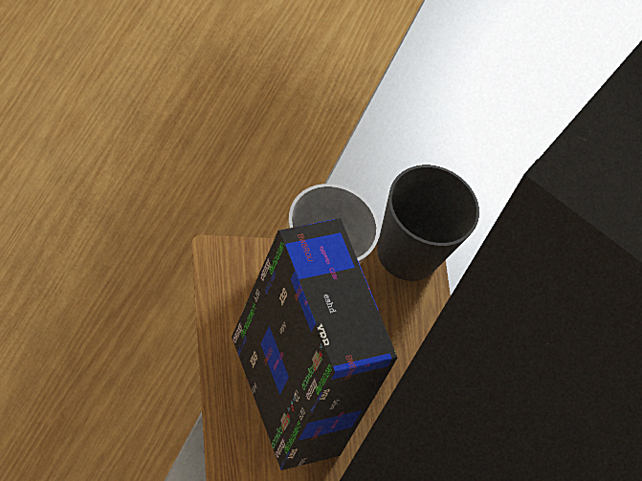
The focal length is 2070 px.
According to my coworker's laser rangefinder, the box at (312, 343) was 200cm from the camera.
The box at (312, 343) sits 200cm from the camera.
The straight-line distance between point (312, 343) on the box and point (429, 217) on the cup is 37cm.
